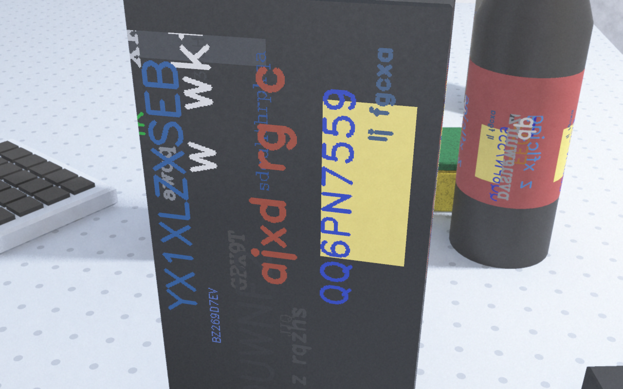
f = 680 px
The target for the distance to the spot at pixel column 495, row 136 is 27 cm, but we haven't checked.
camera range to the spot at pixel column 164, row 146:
20.8 cm
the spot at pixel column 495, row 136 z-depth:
36.3 cm
